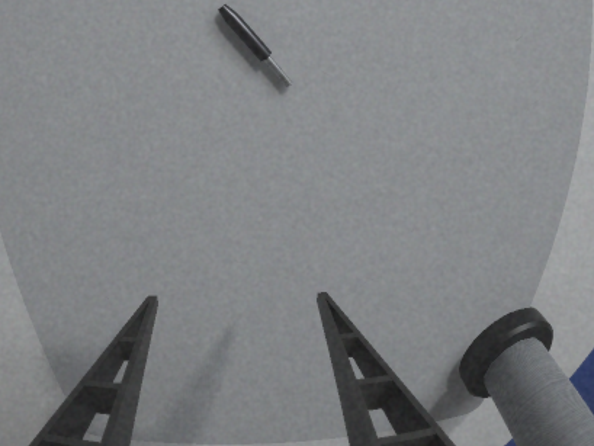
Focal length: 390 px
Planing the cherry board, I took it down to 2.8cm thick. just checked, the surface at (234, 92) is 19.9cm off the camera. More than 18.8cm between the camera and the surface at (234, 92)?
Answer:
Yes
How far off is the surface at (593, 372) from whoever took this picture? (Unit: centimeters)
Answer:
202.9
